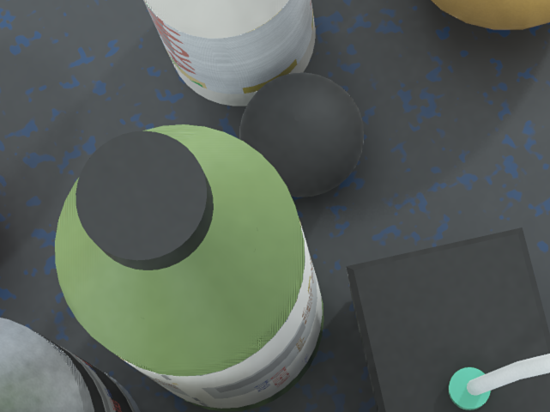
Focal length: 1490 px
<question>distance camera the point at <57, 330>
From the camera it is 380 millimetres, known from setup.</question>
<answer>Based on your figure, 380 millimetres.</answer>
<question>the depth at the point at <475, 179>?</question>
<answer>The camera is 380 millimetres from the point at <475, 179>.</answer>
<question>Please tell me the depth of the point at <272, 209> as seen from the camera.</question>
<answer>Depth: 276 millimetres.</answer>
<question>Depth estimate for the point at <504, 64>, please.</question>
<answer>The camera is 386 millimetres from the point at <504, 64>.</answer>
